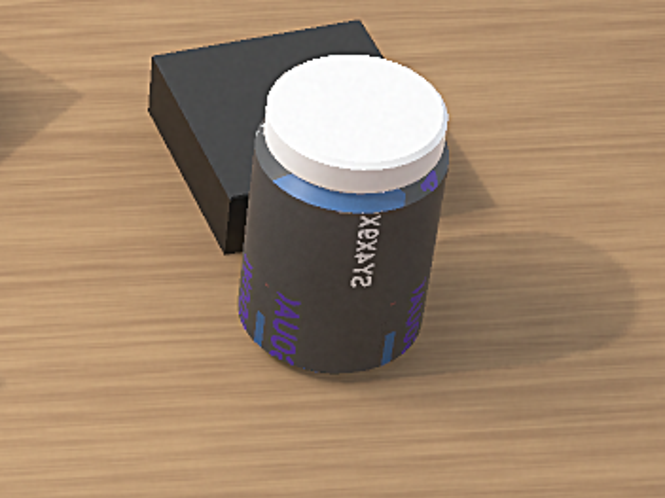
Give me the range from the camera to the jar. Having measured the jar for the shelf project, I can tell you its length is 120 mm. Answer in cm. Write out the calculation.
Physical size ≈ 12.0 cm (from the question)
Endpoints: (327, 371), (362, 55)
Size in pixels = √((362 - 327)² + (371 - 55)²) = 318 px
Focal length ≈ 3010 px
Distance = focal length × physical size / size in pixels = 3010 × 12.0 / 318 = 113.6 cm
